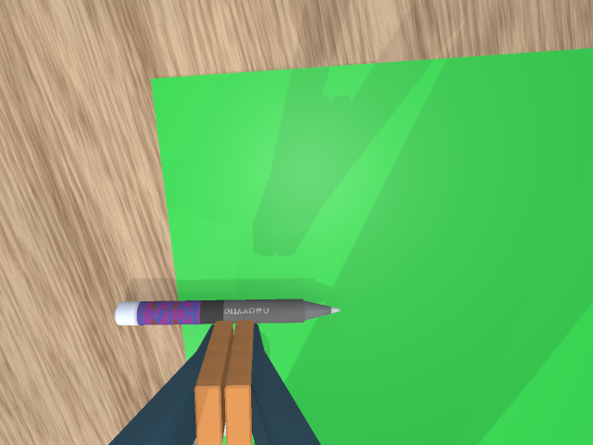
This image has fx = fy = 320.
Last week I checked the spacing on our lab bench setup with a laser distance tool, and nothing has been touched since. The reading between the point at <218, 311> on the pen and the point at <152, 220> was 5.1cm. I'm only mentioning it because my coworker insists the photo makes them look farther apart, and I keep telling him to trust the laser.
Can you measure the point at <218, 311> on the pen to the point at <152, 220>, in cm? 5.1
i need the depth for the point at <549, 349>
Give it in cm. 17.1
